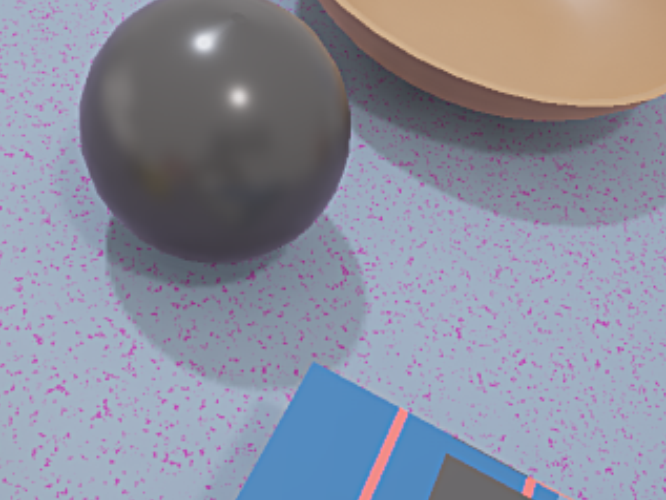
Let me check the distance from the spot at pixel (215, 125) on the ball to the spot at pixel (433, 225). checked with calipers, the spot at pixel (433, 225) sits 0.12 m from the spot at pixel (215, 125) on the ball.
0.12 m.
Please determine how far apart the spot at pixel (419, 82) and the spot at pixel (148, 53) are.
Around 0.128 m.
